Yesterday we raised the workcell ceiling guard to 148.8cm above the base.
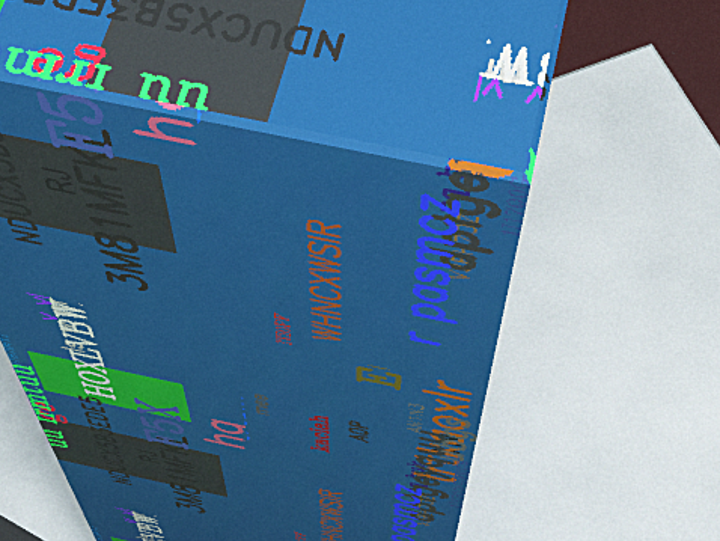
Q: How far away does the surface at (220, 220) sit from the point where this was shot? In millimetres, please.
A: 168 mm
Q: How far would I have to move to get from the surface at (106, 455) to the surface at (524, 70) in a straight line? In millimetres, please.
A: 127 mm
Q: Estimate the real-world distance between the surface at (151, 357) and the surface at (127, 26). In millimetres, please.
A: 66 mm
